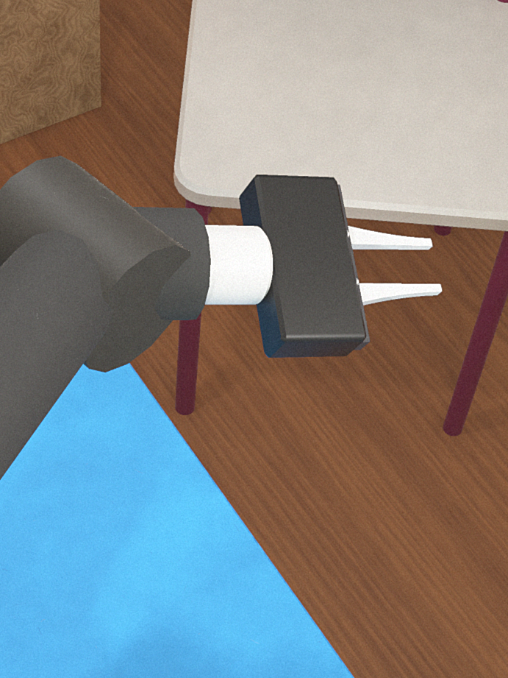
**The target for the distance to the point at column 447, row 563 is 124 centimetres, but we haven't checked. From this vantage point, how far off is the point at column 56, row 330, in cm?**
75.2 centimetres

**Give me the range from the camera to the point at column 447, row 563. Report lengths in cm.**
187.6 centimetres

